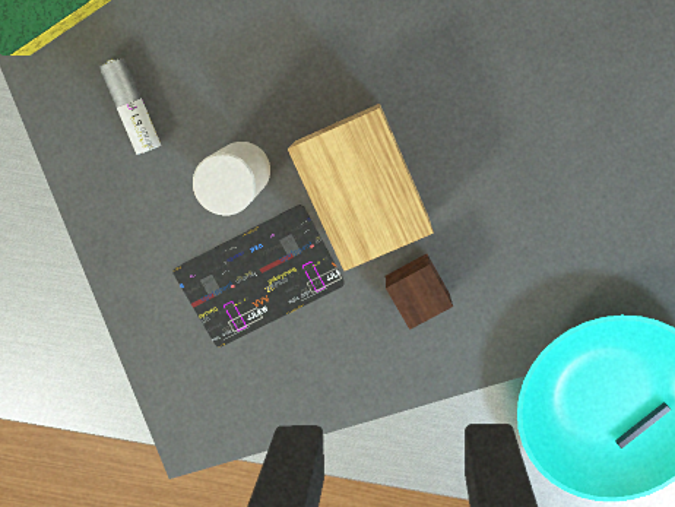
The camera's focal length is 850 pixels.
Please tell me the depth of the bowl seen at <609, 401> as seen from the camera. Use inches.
19.6
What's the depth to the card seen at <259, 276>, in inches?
19.5
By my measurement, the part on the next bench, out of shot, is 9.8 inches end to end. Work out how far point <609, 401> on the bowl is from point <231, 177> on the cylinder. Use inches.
10.2
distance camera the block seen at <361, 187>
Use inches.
17.2
